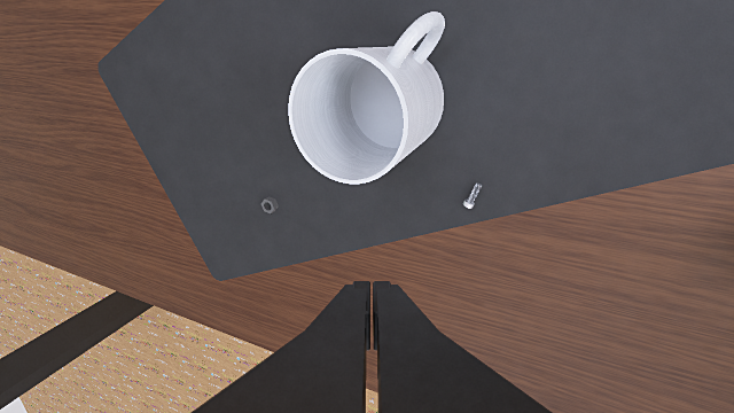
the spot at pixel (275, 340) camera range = 52.8 centimetres.
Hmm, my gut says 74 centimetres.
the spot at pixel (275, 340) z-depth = 52.8 centimetres.
